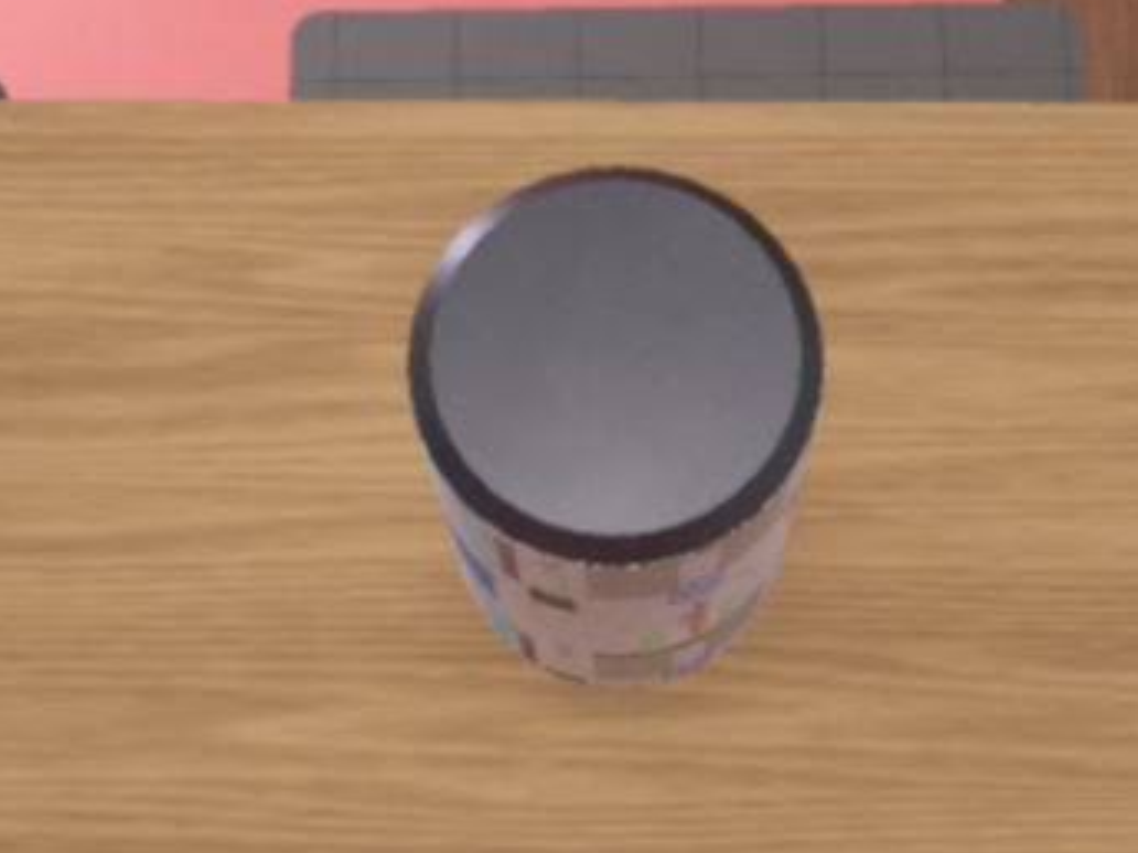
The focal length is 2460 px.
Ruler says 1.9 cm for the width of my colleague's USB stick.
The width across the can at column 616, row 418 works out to 6.1 cm.
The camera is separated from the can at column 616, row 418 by 38.1 cm.
